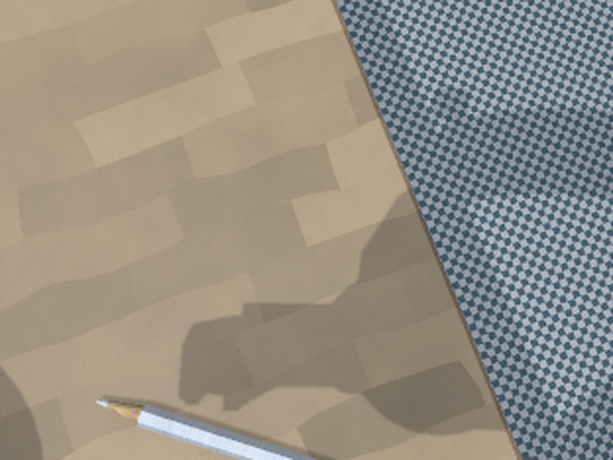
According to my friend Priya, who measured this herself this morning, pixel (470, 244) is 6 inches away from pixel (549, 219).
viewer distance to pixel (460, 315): 10 inches.
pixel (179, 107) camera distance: 10 inches.
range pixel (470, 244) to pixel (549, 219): 6 inches.
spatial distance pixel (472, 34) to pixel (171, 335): 44 inches.
